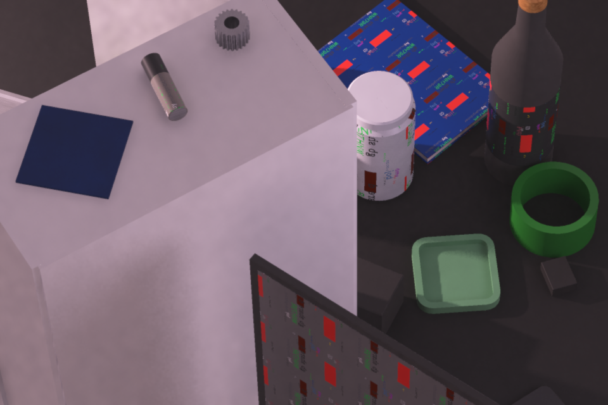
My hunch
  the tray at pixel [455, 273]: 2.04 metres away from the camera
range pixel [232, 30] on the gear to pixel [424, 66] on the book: 0.7 metres
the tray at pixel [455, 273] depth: 2.76 metres
